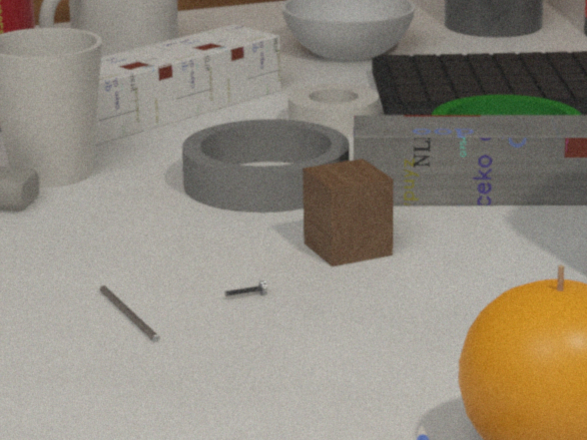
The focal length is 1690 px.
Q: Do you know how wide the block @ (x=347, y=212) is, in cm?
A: Roughly 4.7 cm
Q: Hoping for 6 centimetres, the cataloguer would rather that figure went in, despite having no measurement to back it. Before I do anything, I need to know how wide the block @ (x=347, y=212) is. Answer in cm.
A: Roughly 4.7 cm
